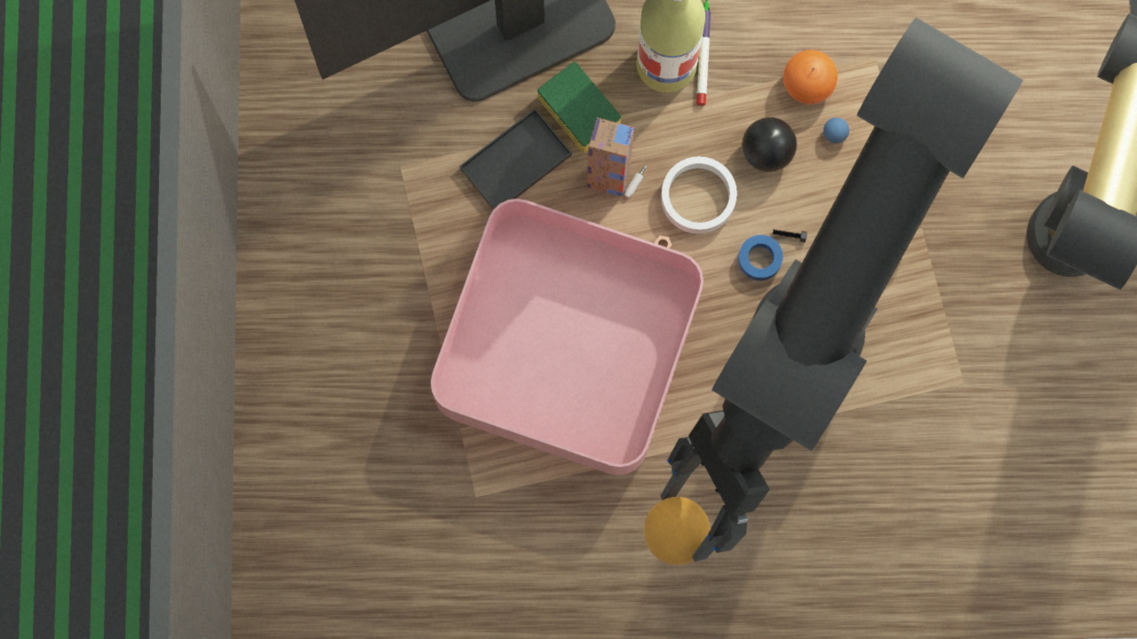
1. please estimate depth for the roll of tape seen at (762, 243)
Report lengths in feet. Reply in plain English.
9.5 feet from the camera.
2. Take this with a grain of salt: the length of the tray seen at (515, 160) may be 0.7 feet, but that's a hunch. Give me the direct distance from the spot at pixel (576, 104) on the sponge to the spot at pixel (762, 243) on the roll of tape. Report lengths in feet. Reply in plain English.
About 0.9 feet apart.
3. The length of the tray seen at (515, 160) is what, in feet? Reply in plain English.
Roughly 0.4 feet at its longest.
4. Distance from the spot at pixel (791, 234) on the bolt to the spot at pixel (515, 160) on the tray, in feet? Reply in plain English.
That's roughly 1.2 feet.
